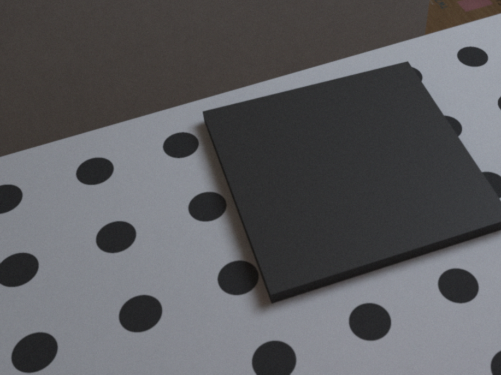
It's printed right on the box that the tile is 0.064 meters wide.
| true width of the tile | 0.064 meters. |
